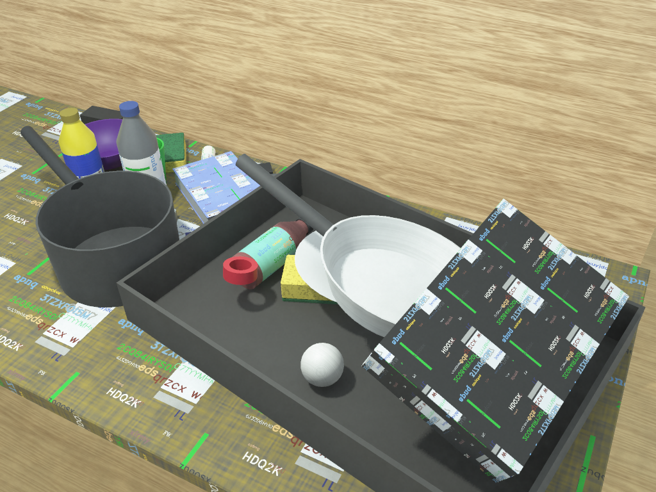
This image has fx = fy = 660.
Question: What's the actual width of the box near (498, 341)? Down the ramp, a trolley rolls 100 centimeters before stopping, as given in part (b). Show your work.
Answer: Depth ~ 74.3 cm
Edges: (433, 279), (568, 394)
Apparent size = sqrt((568 - 433)**2 + (394 - 279)**2) = 177 px
Actual size = depth * apparent size / focal length = 74.3 * 177 / 660 = 19.9 cm
